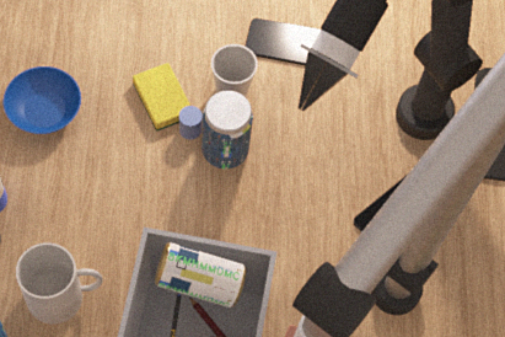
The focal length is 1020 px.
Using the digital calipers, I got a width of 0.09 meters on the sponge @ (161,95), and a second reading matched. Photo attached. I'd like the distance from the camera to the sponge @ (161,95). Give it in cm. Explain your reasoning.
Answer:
Actual size = 9.0 cm (given)
Edge pixels: (143, 105), (180, 87)
Size in pixels = √((180 − 143)² + (105 − 87)²) = 41 px
Distance = focal length × actual size ÷ size in pixels = 1020 × 9.0 ÷ 41 = 223.9 cm
